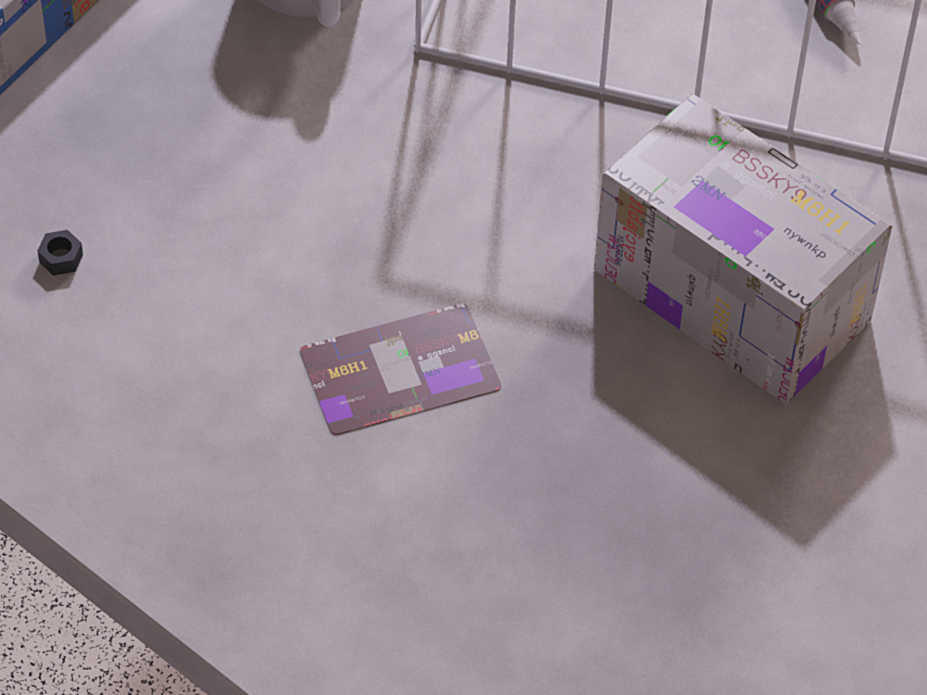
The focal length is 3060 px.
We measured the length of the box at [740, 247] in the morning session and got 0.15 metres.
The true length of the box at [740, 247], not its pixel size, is 0.15 metres.
